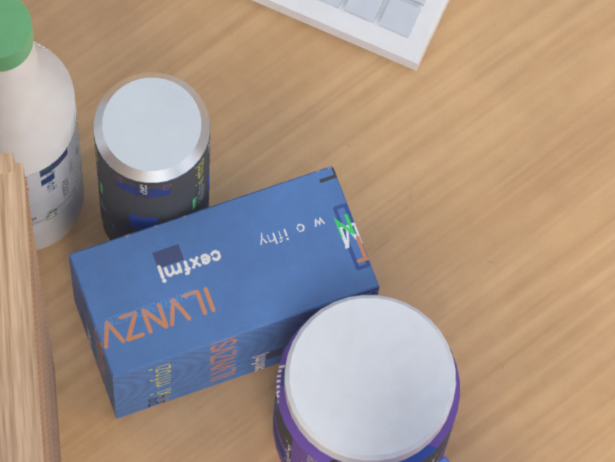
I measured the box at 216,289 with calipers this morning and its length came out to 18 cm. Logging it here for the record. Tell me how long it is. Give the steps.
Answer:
Actual size ≈ 18.0 cm, as given
So the length is 18.0 cm.
